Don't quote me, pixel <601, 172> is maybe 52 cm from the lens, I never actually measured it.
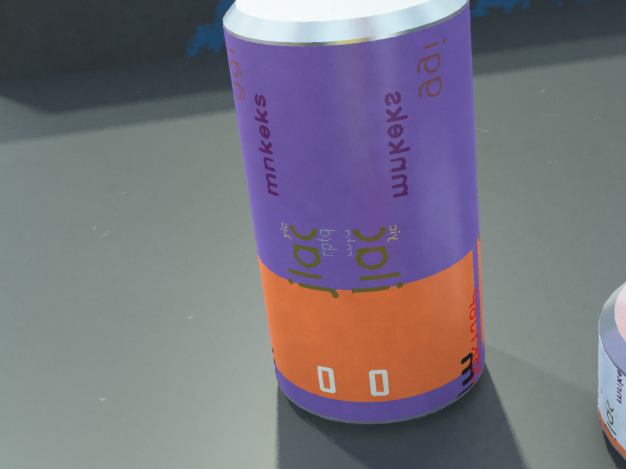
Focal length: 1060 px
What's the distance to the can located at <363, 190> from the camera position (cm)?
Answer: about 27.2 cm
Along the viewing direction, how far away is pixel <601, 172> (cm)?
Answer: about 45 cm
